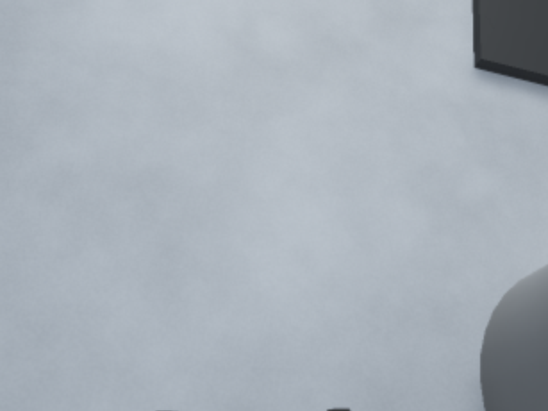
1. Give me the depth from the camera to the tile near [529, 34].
About 9.6 in
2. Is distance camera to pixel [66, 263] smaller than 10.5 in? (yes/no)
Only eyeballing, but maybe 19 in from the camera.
Yes
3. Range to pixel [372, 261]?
About 7.4 in
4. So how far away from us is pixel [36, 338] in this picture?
About 6.1 in
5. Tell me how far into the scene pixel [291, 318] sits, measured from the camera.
About 6.9 in
